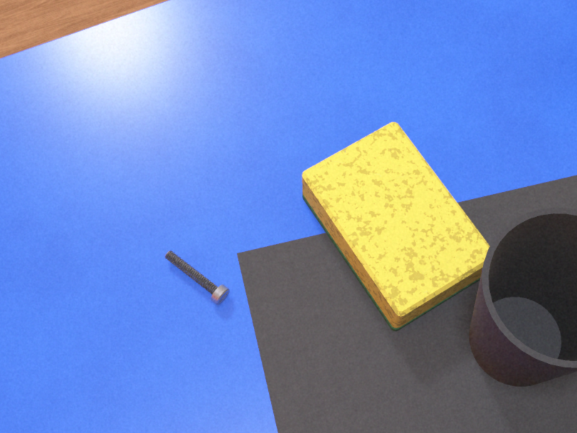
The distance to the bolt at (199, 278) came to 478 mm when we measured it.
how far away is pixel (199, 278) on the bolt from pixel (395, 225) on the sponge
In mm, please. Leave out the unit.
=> 115
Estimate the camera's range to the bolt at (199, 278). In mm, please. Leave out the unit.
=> 478
